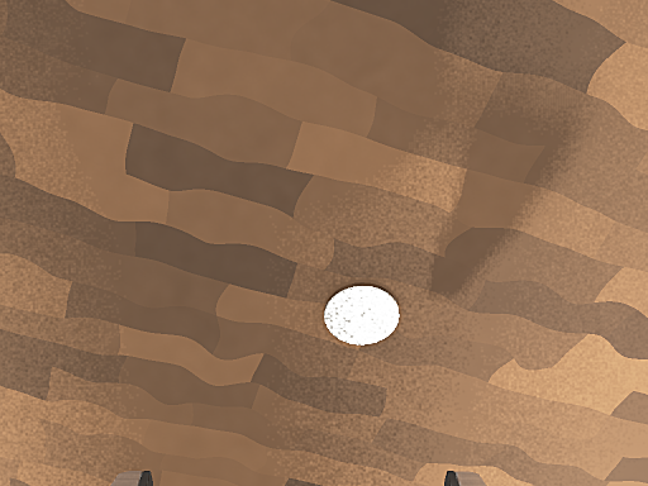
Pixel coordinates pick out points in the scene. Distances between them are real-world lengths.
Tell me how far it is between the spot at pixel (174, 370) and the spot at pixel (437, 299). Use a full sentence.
A string stretched from the spot at pixel (174, 370) to the spot at pixel (437, 299) would measure 0.082 m.

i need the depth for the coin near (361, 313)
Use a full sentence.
The range from the camera to the coin near (361, 313) is 0.153 m.

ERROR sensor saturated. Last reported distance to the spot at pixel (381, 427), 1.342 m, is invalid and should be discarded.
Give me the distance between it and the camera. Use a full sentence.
The camera is separated from the spot at pixel (381, 427) by 0.18 m.

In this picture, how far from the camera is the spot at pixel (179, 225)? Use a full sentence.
Seen from the camera, the spot at pixel (179, 225) lies at a depth of 0.14 m.

